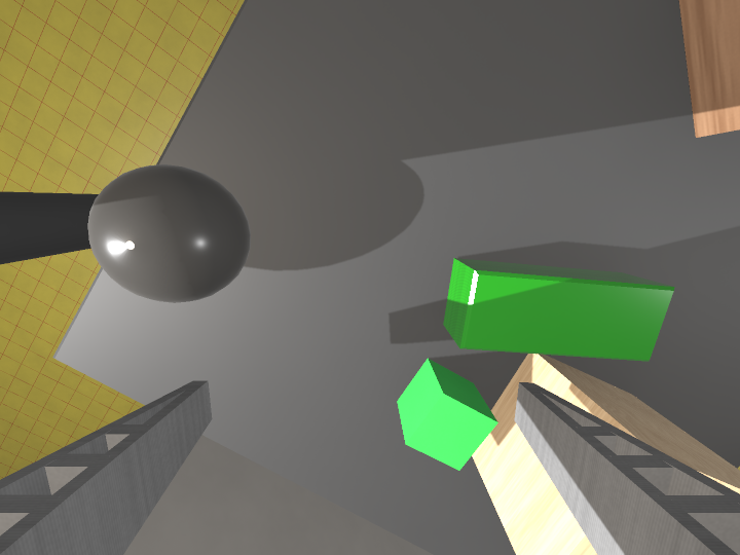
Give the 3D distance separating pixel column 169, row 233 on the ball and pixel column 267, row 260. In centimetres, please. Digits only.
4.5

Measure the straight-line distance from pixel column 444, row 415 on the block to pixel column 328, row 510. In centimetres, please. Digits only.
46.8

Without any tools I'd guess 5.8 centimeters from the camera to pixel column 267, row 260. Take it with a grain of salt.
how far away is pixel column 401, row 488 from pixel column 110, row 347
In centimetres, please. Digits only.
15

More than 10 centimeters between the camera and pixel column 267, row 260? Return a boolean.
true

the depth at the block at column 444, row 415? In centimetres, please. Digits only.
11.2

